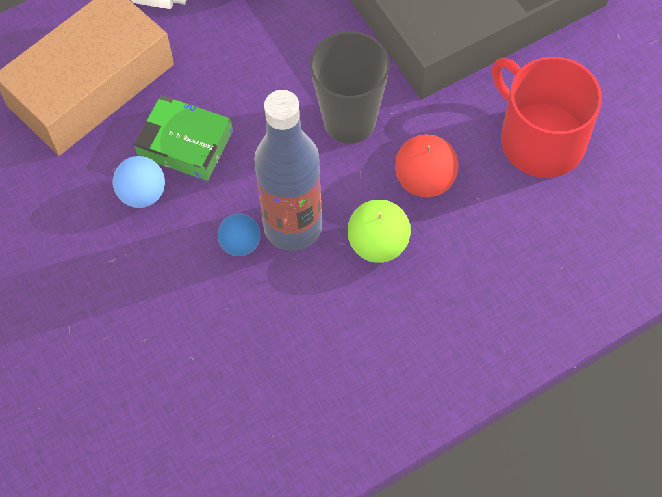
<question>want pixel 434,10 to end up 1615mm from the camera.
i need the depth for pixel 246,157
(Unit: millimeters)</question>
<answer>1309mm.</answer>
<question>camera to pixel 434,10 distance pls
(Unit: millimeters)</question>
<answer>1383mm.</answer>
